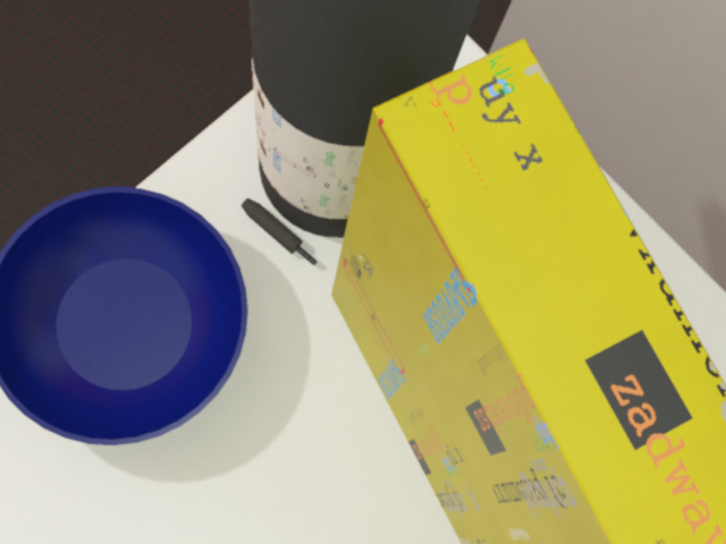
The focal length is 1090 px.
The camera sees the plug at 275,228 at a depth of 0.605 m.
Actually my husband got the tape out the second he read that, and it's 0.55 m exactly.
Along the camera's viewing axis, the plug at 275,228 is 0.55 m out.
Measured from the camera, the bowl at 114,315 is 0.539 m away.
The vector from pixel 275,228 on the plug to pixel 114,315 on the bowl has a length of 0.091 m.
